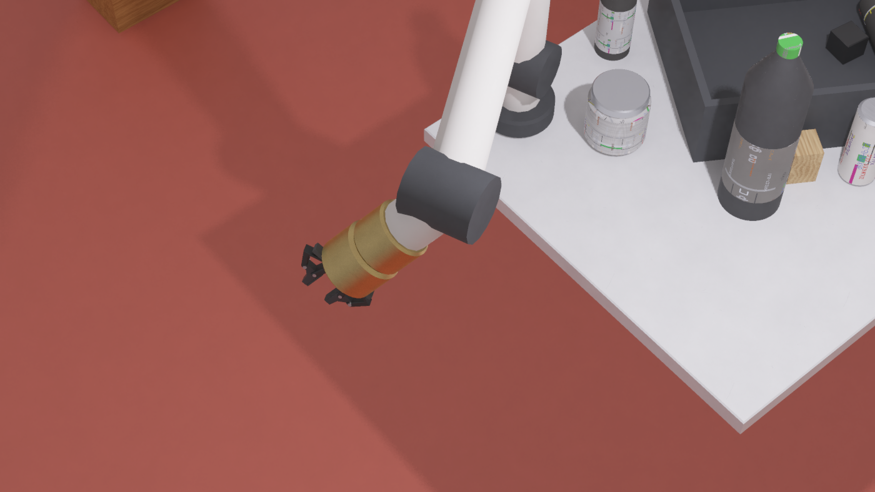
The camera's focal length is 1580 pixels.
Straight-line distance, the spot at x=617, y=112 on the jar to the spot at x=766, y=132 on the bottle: 0.7 ft.
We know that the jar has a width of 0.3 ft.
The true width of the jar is 0.3 ft.
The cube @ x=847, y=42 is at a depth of 8 ft.
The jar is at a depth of 7.5 ft.
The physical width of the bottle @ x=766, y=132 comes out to 0.3 ft.
